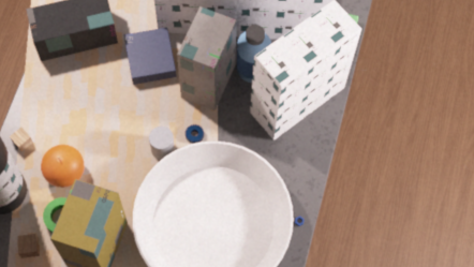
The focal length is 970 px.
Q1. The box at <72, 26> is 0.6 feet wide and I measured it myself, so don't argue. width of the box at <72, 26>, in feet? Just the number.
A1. 0.6

